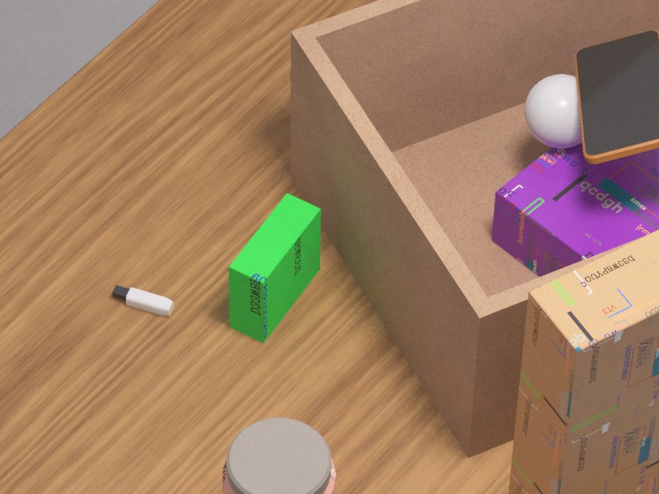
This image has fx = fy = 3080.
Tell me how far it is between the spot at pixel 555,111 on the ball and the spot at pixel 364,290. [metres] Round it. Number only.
0.2
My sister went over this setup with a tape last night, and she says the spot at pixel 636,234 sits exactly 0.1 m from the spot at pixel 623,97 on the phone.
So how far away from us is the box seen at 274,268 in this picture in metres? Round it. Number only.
2.2
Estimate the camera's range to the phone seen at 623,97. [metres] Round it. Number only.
2.2
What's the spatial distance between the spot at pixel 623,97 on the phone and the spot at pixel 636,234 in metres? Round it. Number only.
0.1
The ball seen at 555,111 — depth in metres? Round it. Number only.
2.2
